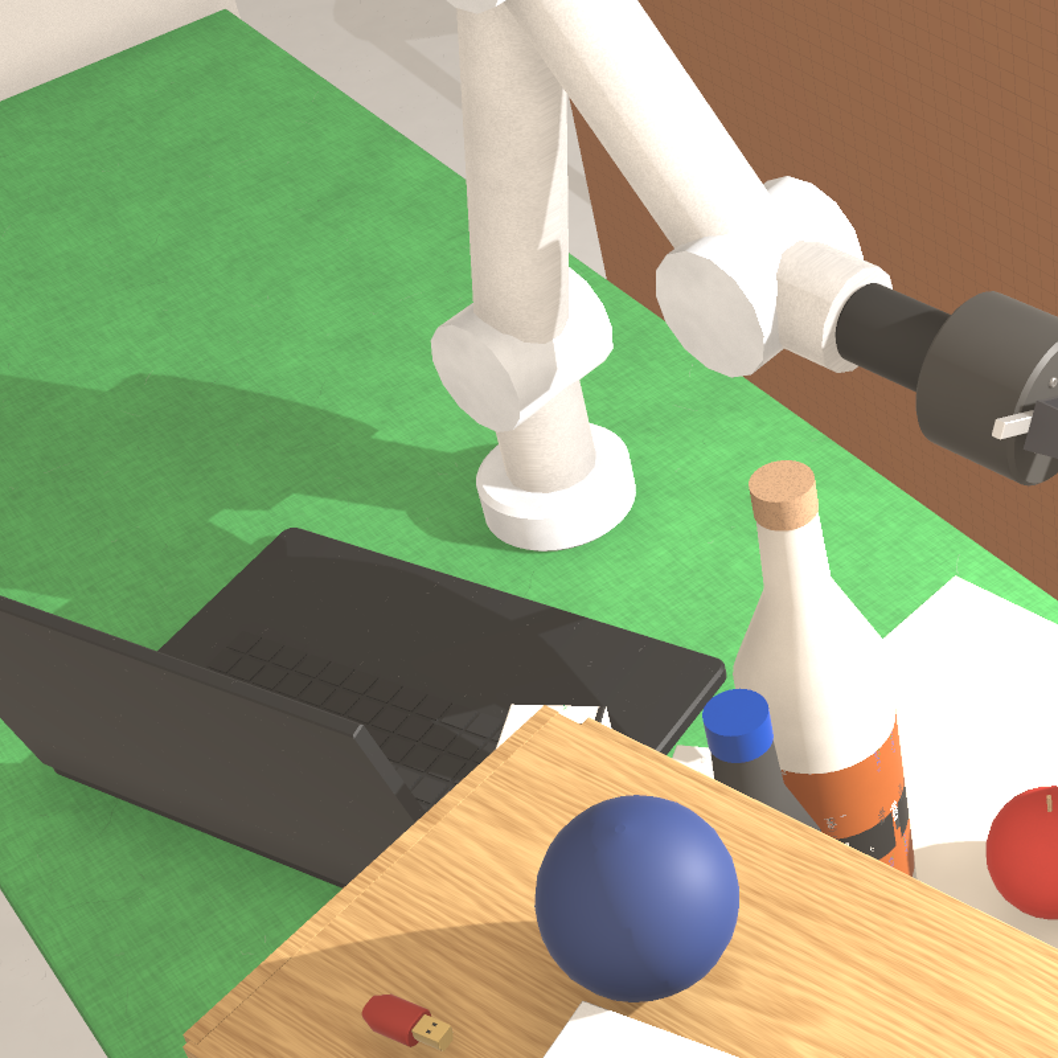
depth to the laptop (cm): 140.2
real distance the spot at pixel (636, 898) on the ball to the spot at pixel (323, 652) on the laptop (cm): 68.5
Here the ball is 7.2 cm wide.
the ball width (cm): 7.2
